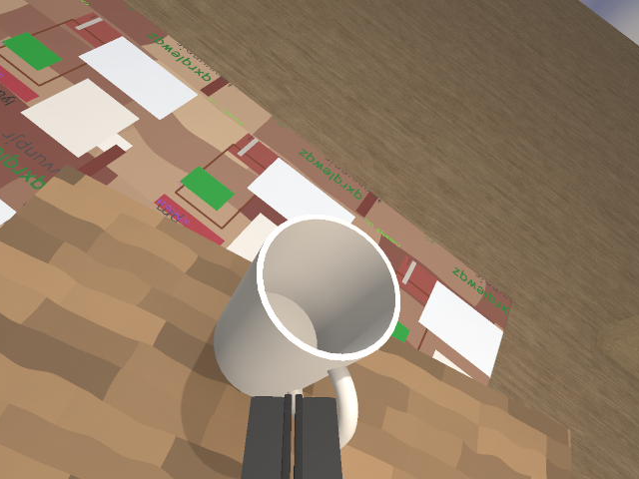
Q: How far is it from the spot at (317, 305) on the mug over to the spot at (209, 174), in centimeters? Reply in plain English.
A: Roughly 14.6 cm in a straight line.
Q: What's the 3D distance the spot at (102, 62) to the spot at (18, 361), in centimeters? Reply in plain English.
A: 26.1 cm
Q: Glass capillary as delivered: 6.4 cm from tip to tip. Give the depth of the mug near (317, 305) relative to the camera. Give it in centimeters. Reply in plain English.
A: About 30 cm.
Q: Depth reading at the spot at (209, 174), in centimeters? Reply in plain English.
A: The depth is 34.8 cm.
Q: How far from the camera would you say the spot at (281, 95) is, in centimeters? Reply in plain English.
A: 163.7 cm or so.
